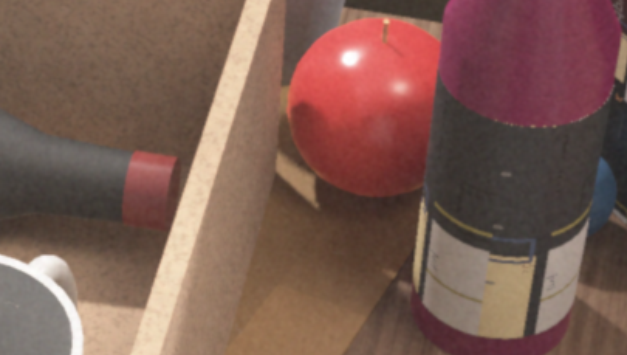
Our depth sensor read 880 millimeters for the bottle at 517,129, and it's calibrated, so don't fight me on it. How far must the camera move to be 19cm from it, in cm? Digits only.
69
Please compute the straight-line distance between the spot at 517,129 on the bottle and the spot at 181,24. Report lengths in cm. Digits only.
18.4
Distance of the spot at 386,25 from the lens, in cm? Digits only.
99.7
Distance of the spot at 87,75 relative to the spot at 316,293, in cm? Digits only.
14.6
